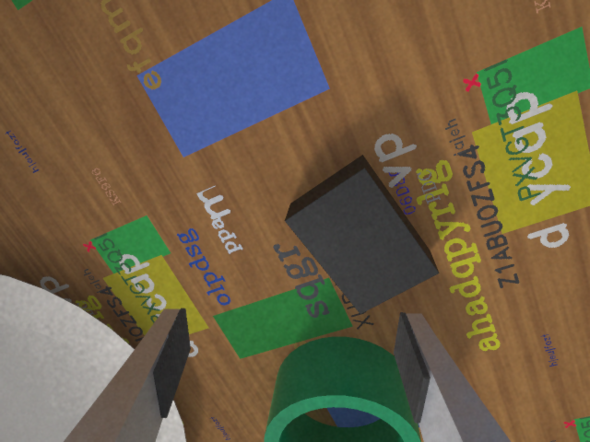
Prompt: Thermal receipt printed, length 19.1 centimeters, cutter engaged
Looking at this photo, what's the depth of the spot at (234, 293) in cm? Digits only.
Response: 25.6

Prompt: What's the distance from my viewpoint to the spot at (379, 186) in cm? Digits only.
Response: 19.5

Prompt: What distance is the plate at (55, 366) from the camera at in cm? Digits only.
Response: 29.8

